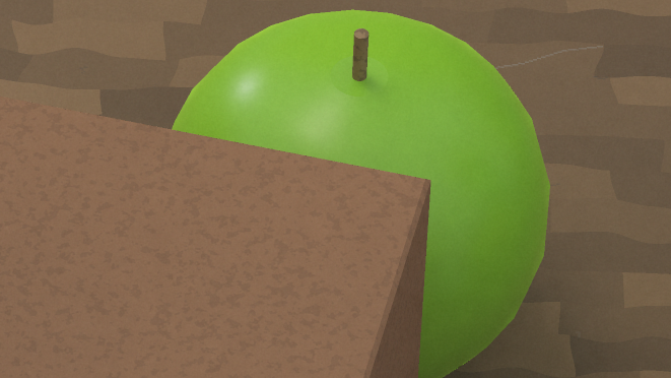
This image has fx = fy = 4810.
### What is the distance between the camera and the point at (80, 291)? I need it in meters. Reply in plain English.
In camera coordinates, the point at (80, 291) has a depth of 0.759 m.

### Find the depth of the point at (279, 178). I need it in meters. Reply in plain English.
Measured from the camera, the point at (279, 178) is 0.777 m away.

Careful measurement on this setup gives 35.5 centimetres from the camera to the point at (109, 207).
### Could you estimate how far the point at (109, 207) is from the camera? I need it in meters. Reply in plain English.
The distance from the camera to the point at (109, 207) is 0.355 m.

